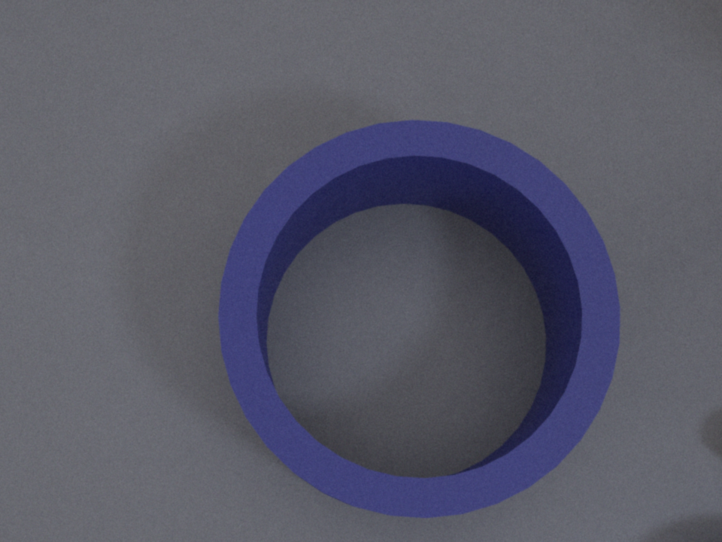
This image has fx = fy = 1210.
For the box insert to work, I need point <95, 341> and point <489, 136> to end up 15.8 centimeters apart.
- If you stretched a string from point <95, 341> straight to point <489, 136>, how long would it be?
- The Euclidean distance from point <95, 341> to point <489, 136> measures 12.1 centimeters.
